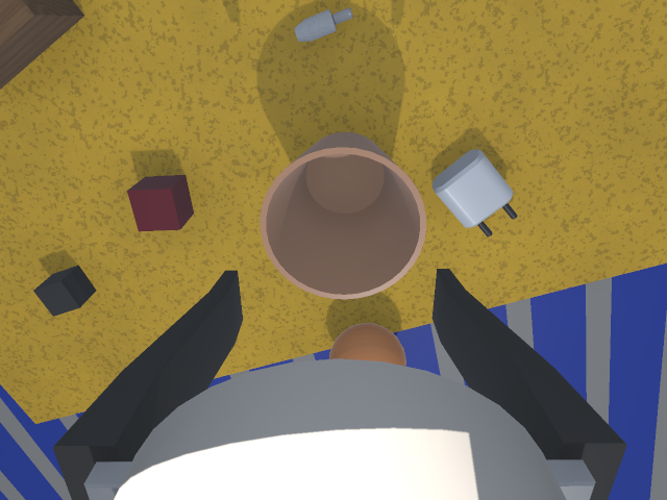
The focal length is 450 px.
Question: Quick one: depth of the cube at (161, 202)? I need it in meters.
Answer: About 0.28 meters from the camera.

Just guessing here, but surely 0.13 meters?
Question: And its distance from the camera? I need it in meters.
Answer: 0.28 meters from the camera.

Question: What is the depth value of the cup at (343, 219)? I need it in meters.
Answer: It's 0.3 meters away.

